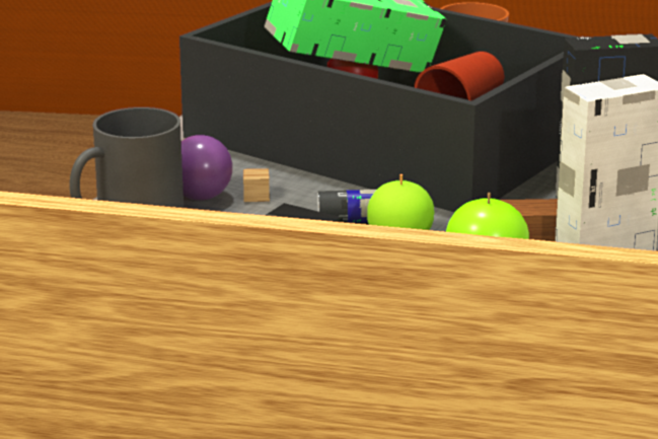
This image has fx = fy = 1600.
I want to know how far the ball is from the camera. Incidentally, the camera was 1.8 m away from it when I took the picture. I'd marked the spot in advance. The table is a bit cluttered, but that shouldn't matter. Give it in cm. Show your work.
Distance from the camera ≈ 180.0 cm (your figure)
There's nothing to calculate: the depth is 180.0 cm.
